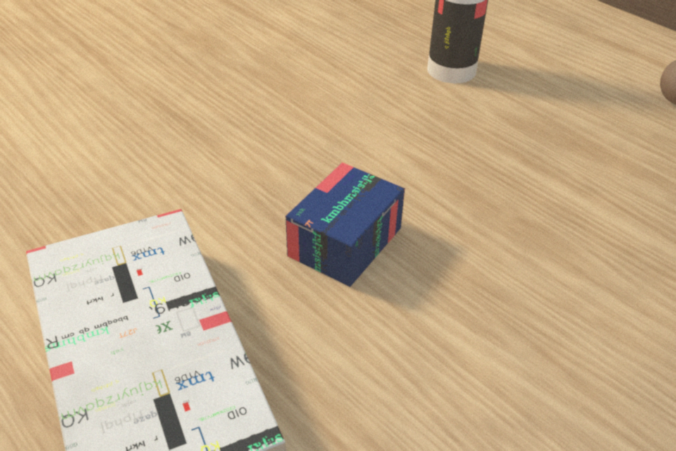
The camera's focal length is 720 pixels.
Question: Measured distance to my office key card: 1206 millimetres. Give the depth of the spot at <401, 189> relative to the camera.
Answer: 471 millimetres

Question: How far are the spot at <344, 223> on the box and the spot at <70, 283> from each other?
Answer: 165 millimetres

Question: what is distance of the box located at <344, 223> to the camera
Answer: 446 millimetres

